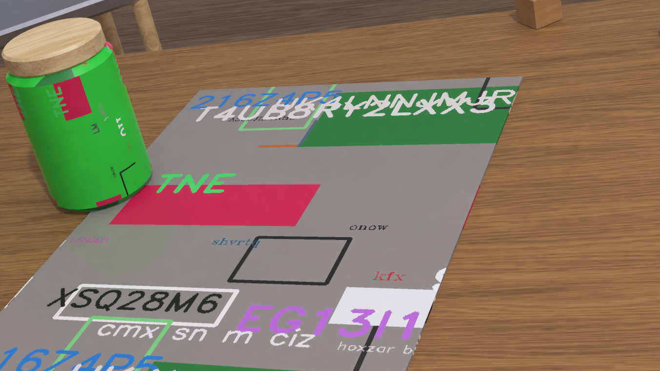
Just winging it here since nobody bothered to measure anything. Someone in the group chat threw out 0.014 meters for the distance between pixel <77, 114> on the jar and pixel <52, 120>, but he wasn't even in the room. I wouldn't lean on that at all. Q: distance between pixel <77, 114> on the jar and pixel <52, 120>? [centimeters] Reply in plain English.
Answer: Straight-line distance, pixel <77, 114> on the jar to pixel <52, 120>: 1.8 centimetres.
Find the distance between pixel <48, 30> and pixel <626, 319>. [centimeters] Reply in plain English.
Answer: The distance from pixel <48, 30> to pixel <626, 319> is 46.1 centimetres.
